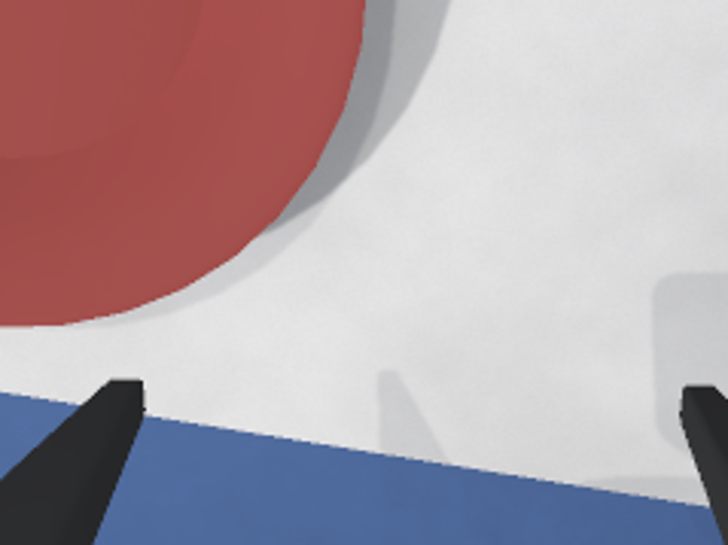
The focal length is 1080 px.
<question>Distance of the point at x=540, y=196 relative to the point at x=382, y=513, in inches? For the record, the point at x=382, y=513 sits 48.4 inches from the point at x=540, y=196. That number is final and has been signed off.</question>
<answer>48.4 inches</answer>
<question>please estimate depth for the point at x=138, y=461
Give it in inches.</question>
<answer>58.2 inches</answer>
